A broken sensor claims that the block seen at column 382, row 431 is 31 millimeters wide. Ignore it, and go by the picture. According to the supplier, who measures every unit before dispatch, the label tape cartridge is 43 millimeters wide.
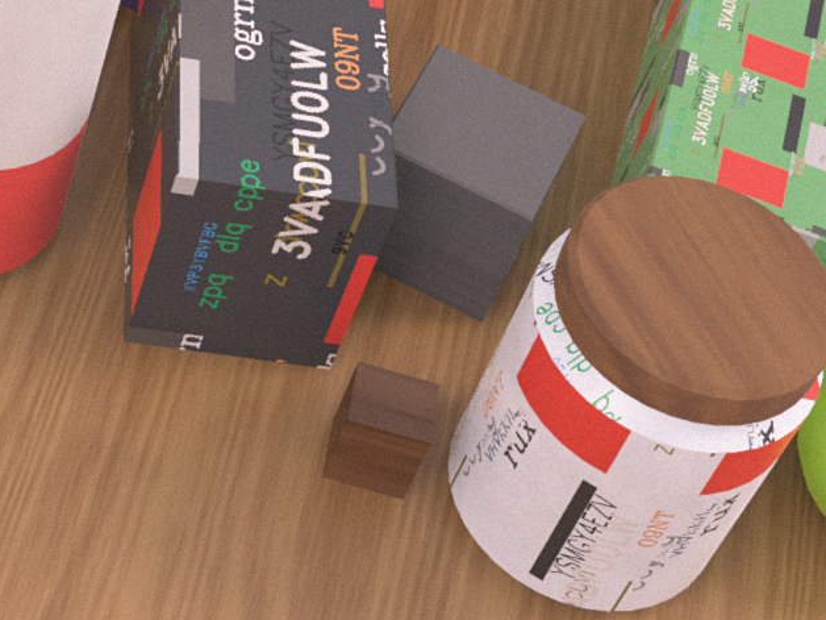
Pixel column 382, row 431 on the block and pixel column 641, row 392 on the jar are 85 millimeters apart.
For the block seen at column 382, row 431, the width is 28 millimeters.
